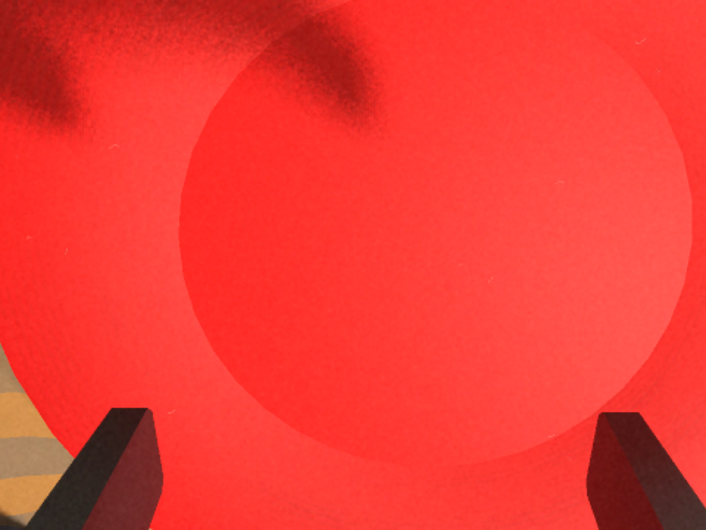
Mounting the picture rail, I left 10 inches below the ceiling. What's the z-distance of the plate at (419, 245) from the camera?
approximately 8 inches

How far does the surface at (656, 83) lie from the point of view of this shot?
approximately 7.1 inches

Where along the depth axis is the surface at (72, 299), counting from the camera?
approximately 8.2 inches

